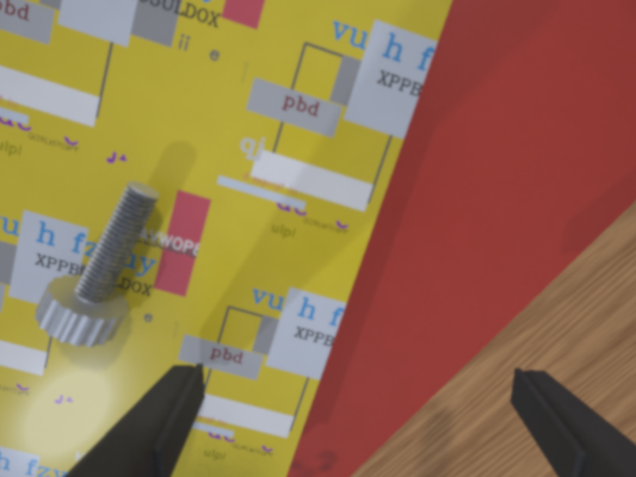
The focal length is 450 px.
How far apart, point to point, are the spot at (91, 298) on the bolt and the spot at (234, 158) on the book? 5 cm
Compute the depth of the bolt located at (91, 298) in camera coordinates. 11 cm
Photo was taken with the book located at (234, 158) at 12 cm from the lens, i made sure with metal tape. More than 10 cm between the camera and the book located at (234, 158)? Yes
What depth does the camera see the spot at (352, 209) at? 12 cm
